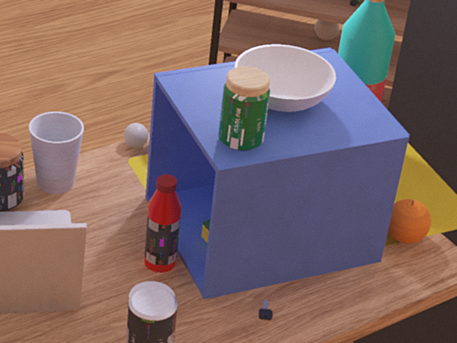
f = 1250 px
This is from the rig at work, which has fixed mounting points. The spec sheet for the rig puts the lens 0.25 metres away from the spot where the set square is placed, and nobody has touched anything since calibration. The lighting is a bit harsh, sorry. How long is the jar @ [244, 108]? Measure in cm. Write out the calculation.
Depth ≈ 174.6 cm
Endpoints: (238, 150), (250, 66)
Apparent size = √((250 - 238)² + (150 - 66)²) = 85 px
Real size = depth × apparent size / focal length = 174.6 × 85 / 1250 = 11.9 cm
